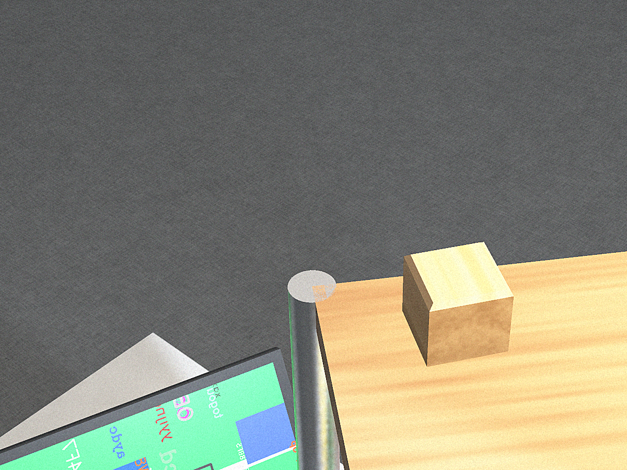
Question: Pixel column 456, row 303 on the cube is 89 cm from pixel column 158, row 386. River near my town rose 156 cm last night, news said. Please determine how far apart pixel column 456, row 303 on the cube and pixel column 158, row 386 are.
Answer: 89 cm

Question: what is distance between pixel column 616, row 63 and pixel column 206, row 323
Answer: 124 cm

